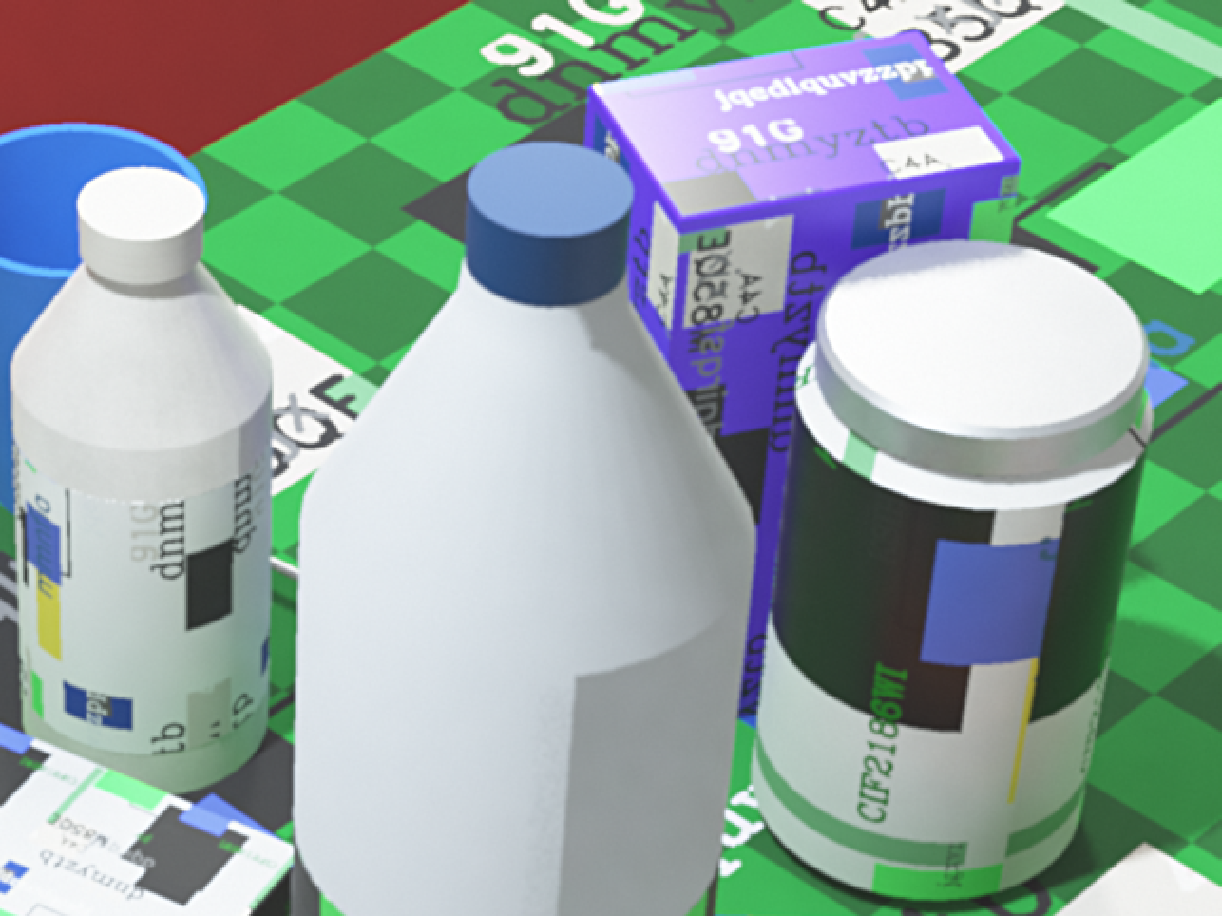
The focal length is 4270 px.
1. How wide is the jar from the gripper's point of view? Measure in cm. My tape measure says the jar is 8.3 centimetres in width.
8.3 centimetres
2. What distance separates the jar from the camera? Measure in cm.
100.3 centimetres
